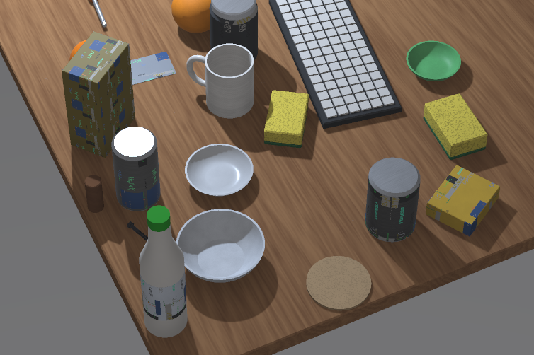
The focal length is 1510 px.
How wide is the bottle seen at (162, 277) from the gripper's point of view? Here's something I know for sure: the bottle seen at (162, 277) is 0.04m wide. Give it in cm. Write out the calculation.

Real size ~ 4.0 cm (given)
Answer: 4.0 cm
